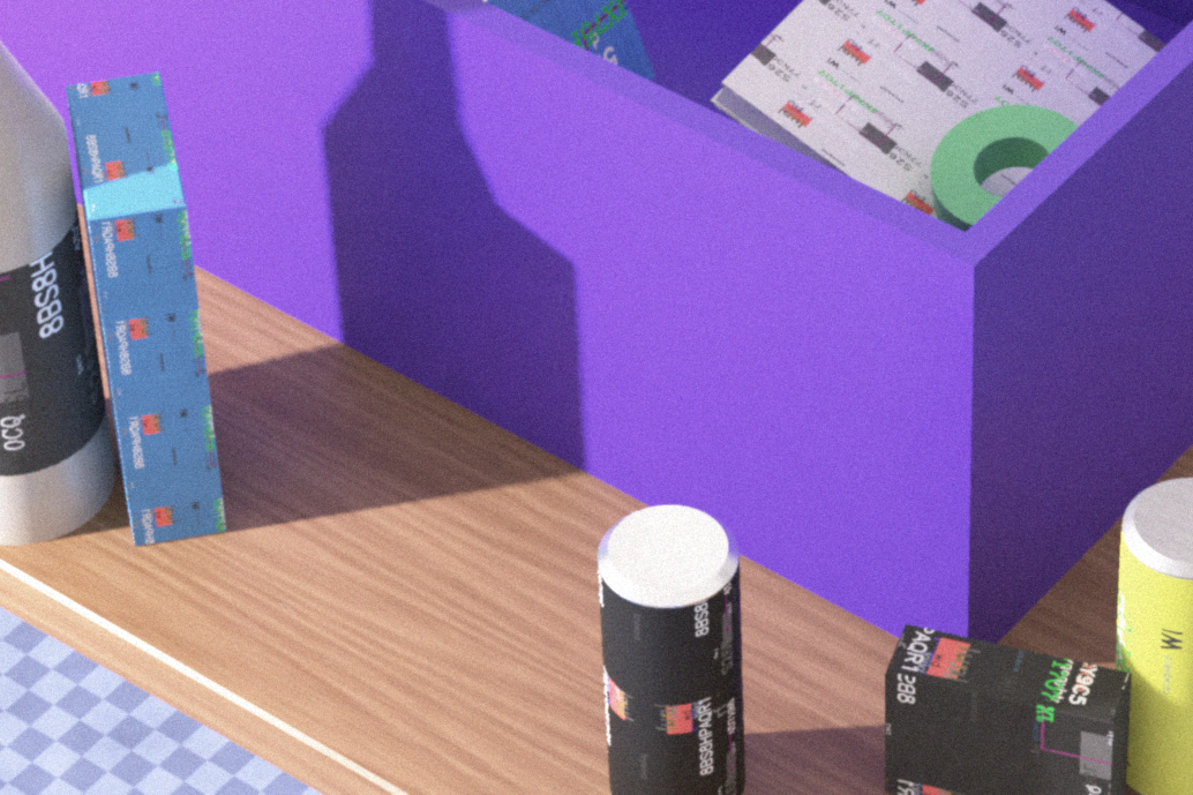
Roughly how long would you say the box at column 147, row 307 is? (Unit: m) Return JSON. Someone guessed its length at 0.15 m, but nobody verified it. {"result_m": 0.2}
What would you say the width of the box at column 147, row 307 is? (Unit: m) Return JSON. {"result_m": 0.04}
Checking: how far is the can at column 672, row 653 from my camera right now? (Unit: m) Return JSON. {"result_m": 1.87}
